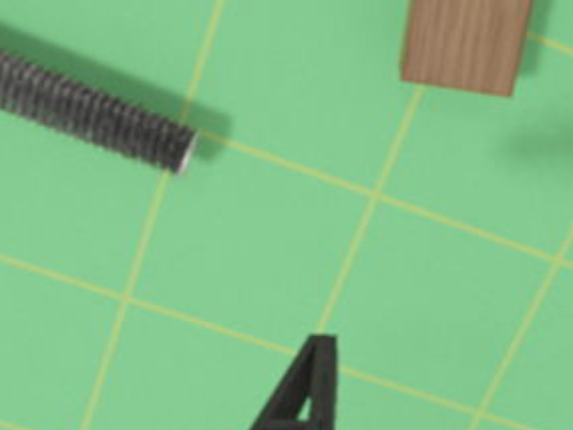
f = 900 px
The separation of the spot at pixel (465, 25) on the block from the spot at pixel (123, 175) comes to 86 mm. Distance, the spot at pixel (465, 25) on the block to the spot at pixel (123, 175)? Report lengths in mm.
It's 86 mm, as stated.
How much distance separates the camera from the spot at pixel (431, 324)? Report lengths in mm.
It's 220 mm away.
